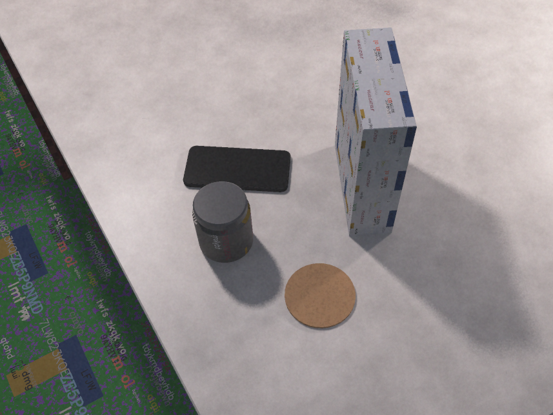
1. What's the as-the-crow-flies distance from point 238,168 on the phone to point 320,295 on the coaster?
240 mm.
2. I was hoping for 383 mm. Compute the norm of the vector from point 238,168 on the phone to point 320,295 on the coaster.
240 mm.
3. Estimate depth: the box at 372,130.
714 mm.
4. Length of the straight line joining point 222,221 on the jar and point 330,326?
192 mm.
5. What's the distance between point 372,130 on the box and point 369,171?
76 mm.
